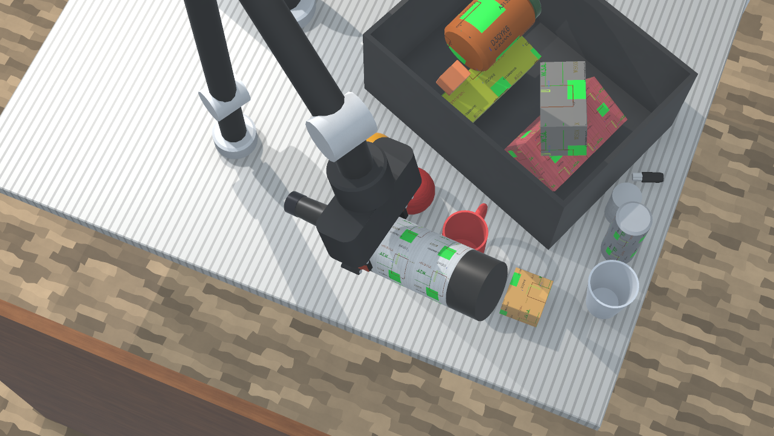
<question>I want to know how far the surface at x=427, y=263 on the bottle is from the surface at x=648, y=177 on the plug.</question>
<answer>59 centimeters.</answer>
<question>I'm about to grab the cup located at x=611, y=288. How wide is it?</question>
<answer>8 centimeters.</answer>
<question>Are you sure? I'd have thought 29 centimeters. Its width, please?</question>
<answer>8 centimeters.</answer>
